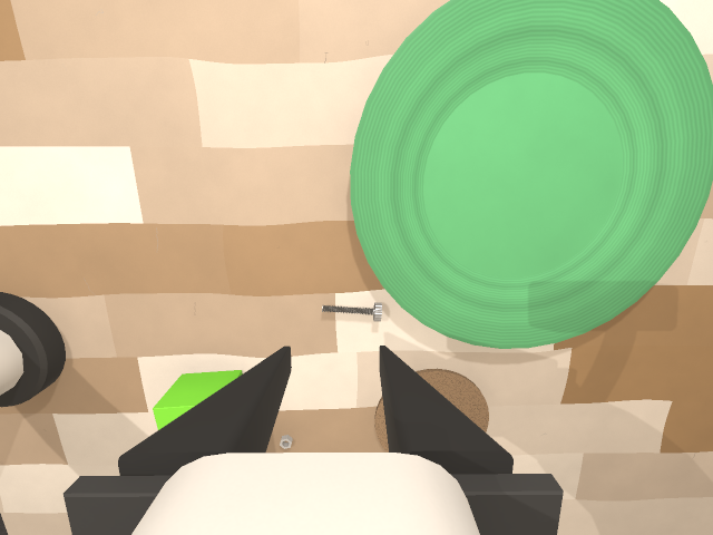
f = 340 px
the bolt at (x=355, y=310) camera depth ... 259 millimeters
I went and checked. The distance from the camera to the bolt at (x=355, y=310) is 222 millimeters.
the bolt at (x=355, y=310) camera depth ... 222 millimeters
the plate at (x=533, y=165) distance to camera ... 204 millimeters
